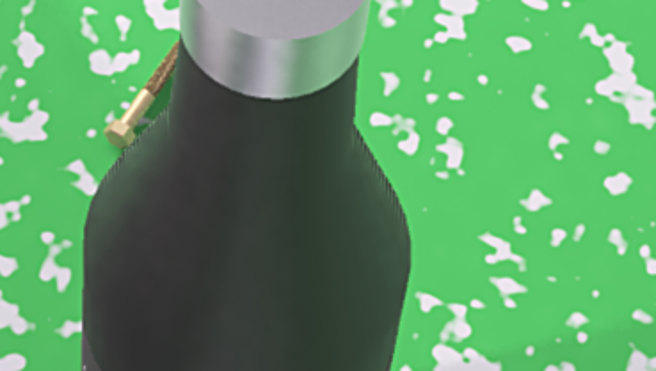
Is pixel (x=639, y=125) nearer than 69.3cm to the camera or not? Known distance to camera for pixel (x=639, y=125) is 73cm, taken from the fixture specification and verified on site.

No

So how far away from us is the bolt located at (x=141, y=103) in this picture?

71.6cm

